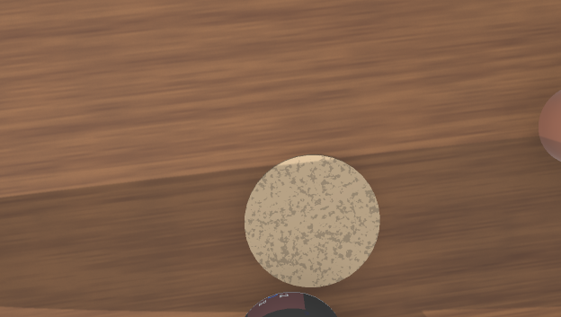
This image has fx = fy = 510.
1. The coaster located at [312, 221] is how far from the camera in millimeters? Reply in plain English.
Around 340 millimeters.
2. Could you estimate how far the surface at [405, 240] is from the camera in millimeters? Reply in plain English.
It's about 346 millimeters away.
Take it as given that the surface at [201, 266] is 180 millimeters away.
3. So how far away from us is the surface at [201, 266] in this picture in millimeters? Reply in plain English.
180 millimeters.
